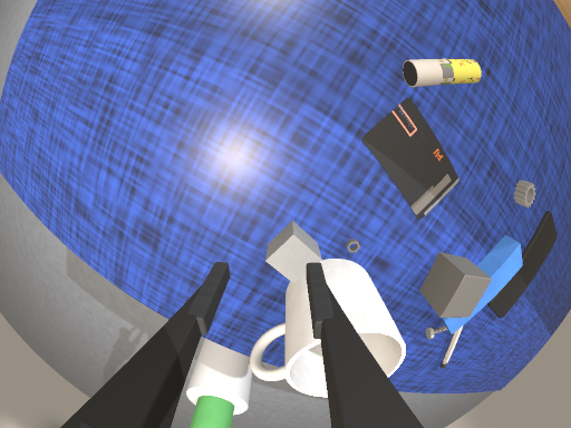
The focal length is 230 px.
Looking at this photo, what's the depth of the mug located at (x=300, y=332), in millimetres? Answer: 126mm.
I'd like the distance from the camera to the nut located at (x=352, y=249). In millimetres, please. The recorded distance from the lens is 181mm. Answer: 181mm.
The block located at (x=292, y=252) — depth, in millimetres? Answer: 154mm.
